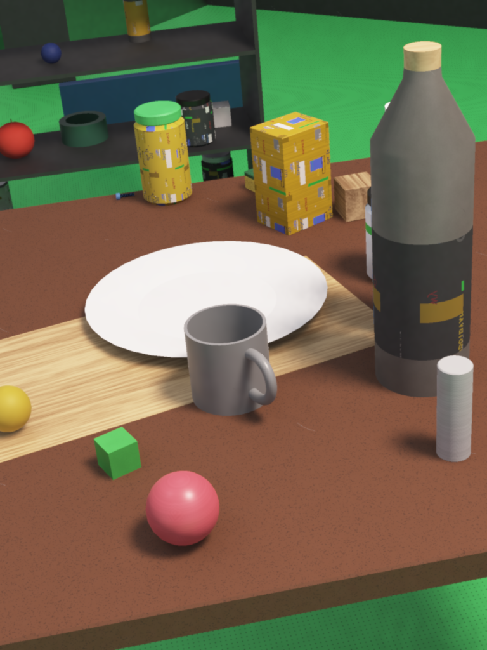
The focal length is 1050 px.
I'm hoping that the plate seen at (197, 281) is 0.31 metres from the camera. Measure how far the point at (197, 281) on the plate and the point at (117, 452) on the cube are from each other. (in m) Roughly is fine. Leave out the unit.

0.35

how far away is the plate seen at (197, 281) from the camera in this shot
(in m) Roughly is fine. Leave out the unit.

1.2

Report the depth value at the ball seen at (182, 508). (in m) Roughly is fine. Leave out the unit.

0.79

